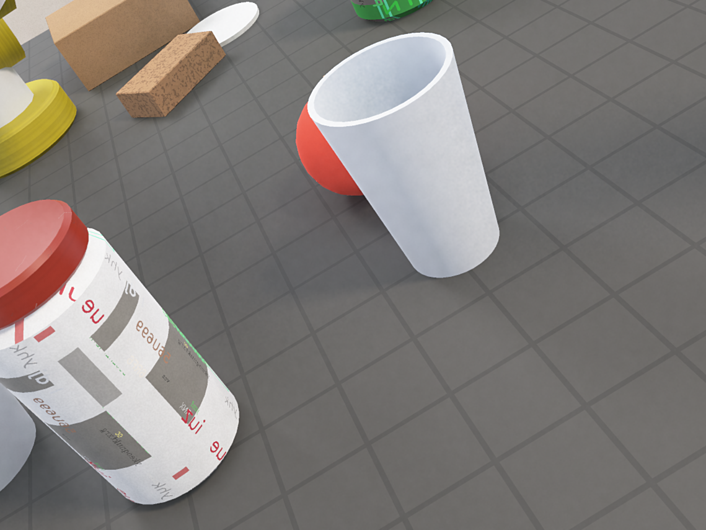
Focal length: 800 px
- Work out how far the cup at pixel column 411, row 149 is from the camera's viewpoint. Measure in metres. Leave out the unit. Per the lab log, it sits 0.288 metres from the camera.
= 0.288
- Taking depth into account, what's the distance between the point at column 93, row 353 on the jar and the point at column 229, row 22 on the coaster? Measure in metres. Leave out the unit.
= 0.465
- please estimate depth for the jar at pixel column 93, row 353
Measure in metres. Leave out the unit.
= 0.262
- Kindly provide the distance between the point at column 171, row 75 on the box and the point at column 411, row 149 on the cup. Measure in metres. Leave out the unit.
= 0.348
